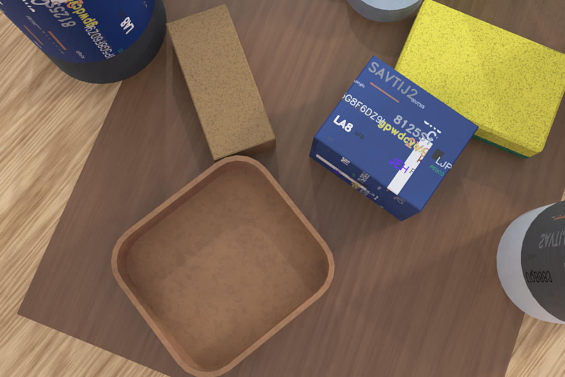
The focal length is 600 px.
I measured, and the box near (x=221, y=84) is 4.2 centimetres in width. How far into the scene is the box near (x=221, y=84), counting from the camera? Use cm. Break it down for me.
Real size: about 4.2 cm (as stated)
Edges: (191, 96), (251, 74)
Apparent size = sqrt((251 - 191)^2 + (96 - 74)^2) = 64 px
Distance from the camera = focal length * real size / apparent size = 600 * 4.2 / 64 = 39.4 cm
